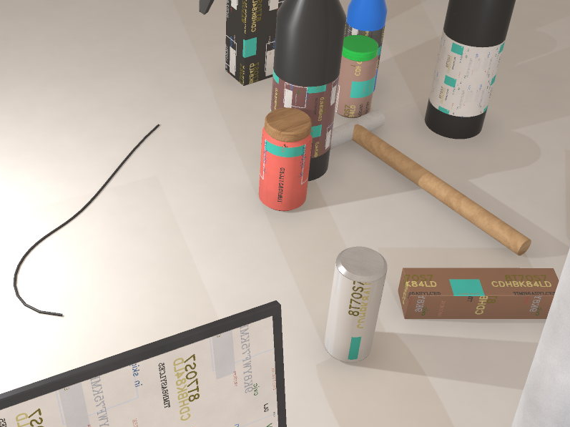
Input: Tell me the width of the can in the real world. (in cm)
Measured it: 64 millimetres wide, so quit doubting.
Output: 6.4 centimetres
